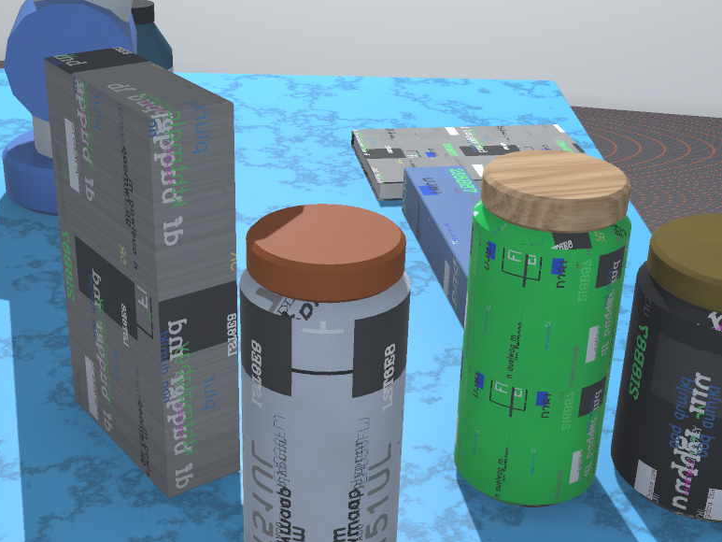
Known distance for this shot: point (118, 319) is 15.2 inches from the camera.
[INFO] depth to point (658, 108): 105.9 inches
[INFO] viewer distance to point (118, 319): 15.2 inches
